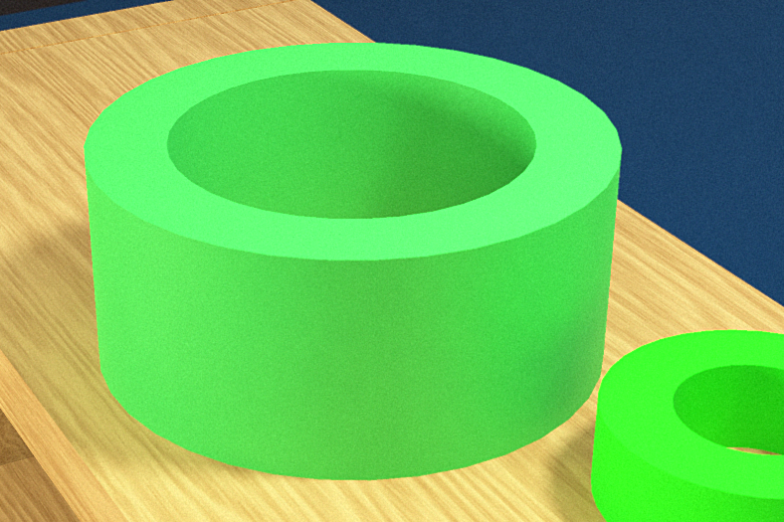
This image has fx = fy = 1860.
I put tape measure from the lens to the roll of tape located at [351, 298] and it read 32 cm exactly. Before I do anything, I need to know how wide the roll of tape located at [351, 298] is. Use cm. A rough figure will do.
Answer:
10
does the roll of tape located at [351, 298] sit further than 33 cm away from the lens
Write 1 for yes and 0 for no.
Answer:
0
